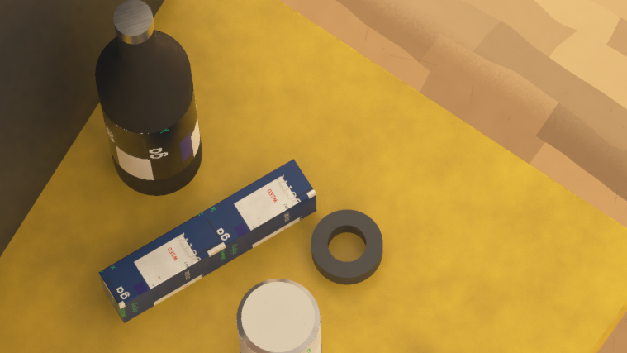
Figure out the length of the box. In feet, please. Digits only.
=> 0.6
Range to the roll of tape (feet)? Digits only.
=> 8.7
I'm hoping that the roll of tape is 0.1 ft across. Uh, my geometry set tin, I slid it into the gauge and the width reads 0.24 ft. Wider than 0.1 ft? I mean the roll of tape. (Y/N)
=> Y.
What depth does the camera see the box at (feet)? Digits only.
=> 8.6
